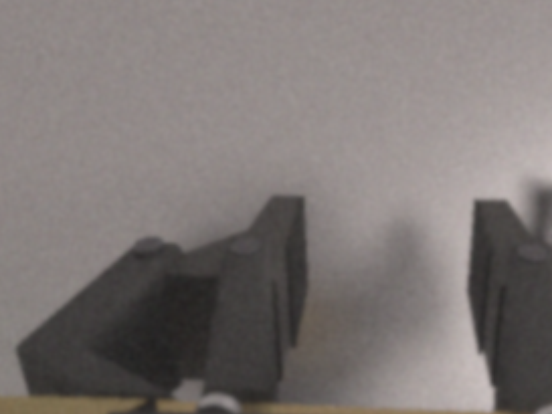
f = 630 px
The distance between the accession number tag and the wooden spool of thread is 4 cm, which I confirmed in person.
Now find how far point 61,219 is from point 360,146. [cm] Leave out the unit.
6.9
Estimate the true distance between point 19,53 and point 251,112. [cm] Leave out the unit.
5.4
